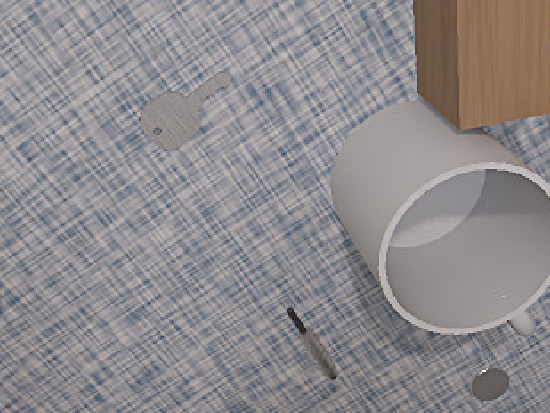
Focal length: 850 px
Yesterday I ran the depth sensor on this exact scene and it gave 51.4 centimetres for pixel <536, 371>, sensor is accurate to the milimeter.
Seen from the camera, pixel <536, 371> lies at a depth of 51.4 centimetres.
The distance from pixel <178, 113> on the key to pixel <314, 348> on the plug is 15.4 centimetres.
